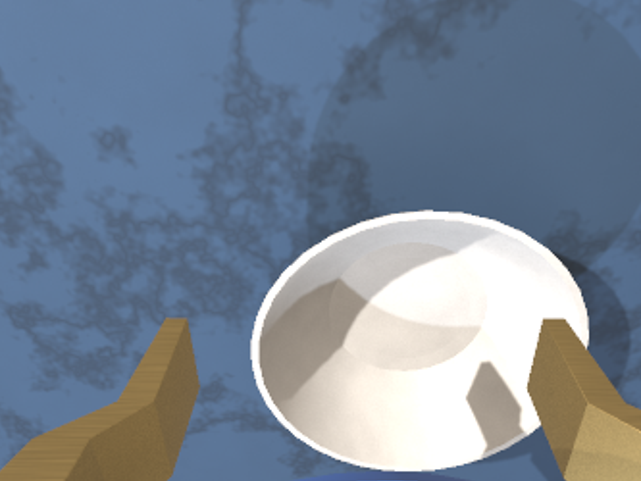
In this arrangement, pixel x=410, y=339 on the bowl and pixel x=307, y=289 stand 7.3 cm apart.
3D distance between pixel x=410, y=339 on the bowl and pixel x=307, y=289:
7.3 cm
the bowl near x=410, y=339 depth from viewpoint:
30.4 cm
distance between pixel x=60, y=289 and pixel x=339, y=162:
17.1 cm
